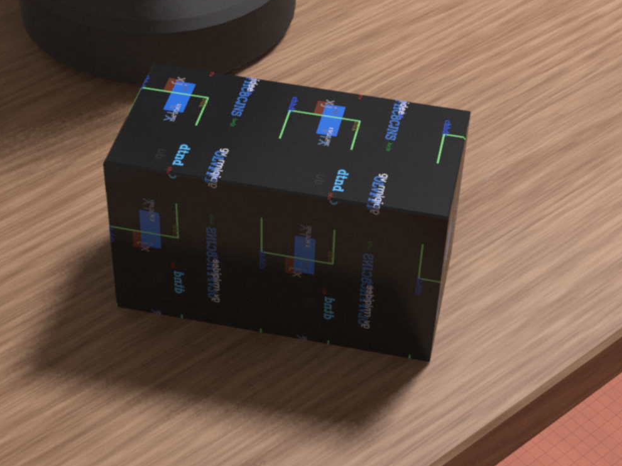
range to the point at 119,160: 471 millimetres
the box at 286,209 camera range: 467 millimetres
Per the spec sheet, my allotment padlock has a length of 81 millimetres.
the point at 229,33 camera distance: 611 millimetres
